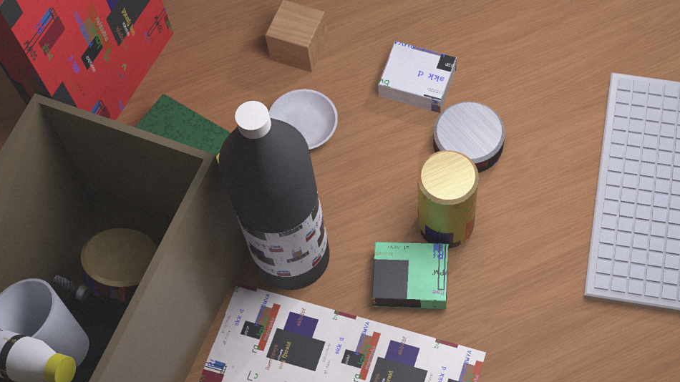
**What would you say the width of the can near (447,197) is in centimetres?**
approximately 6.3 centimetres

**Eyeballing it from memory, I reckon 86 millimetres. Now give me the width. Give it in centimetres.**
approximately 6.3 centimetres

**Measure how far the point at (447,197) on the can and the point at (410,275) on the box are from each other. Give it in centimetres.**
approximately 11.5 centimetres

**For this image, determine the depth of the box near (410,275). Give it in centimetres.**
approximately 119.4 centimetres

